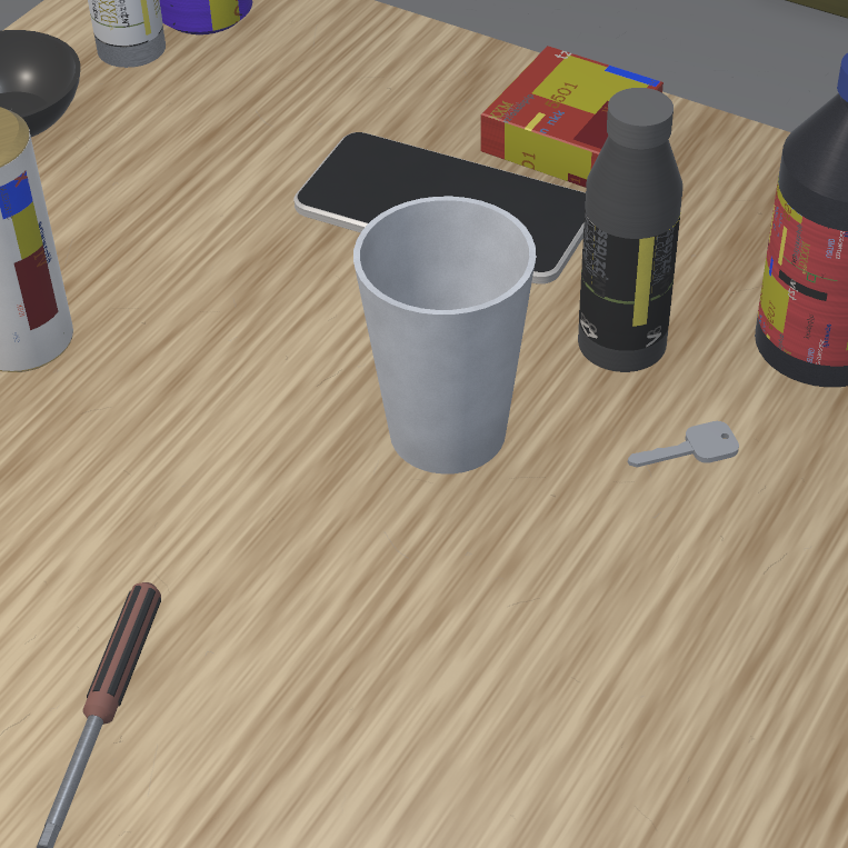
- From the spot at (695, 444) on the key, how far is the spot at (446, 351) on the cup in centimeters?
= 15
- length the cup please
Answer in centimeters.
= 12.9
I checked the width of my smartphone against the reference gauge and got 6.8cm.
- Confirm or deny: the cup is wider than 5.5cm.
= Yes
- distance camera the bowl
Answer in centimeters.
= 106.7
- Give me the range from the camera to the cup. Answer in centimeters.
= 77.5
